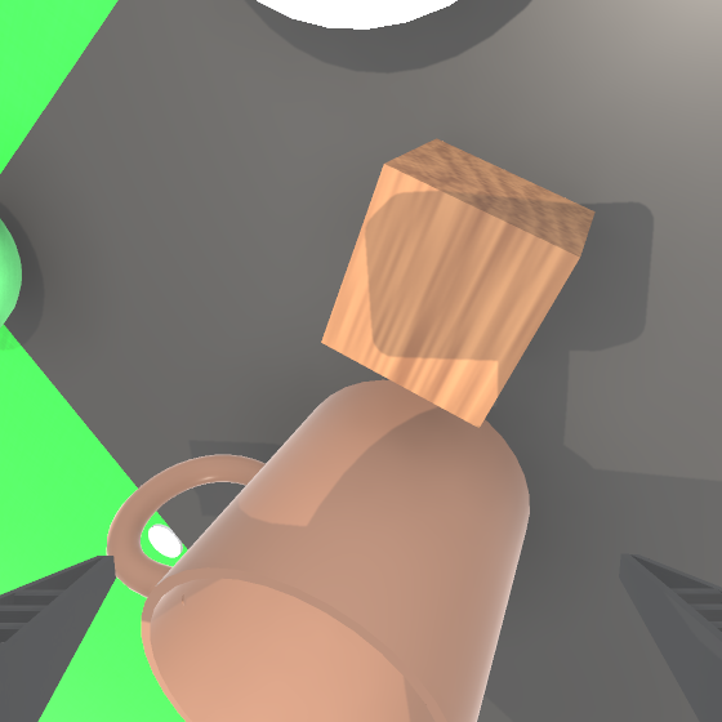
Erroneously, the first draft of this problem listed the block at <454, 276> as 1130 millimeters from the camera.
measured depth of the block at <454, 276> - 141 millimeters
